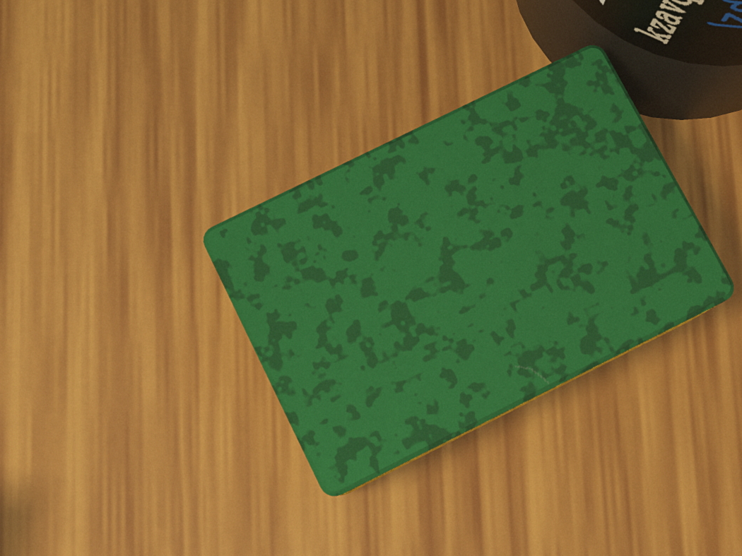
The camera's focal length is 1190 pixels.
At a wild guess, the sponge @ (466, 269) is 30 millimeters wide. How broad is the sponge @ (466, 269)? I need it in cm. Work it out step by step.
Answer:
Depth ~ 26.0 cm
Edges: (401, 135), (533, 399)
Apparent span = sqrt((533 - 401)**2 + (399 - 135)**2) = 295 px
Real span = depth * apparent span / focal length = 26.0 * 295 / 1190 = 6.4 cm
